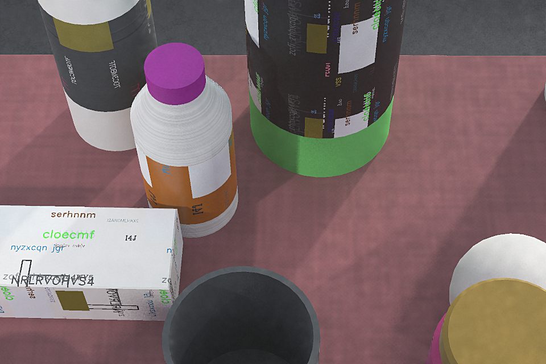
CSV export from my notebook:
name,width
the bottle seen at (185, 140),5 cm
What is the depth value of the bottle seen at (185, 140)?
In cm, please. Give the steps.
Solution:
Actual size ≈ 5.0 cm (your figure)
Edge pixels: (136, 149), (233, 130)
Size in the image = √((233 - 136)² + (149 - 130)²) = 99 px
Focal length ≈ 1010 px
Distance = focal length × actual size / size in the image = 1010 × 5.0 / 99 = 51.0 cm
